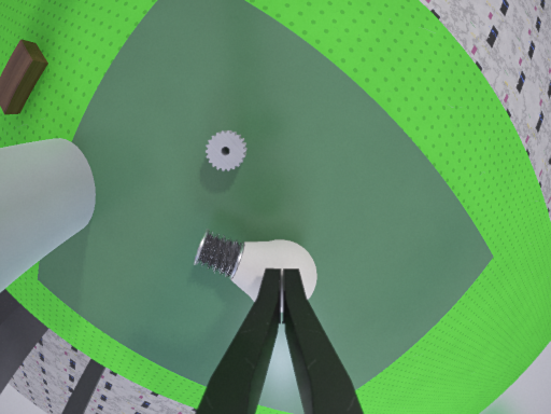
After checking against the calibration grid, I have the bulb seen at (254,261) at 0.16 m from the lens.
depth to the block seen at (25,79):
0.122 m.
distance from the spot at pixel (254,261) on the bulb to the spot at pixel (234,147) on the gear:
0.075 m.
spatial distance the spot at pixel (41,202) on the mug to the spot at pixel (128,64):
0.119 m.
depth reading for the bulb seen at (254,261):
0.16 m.
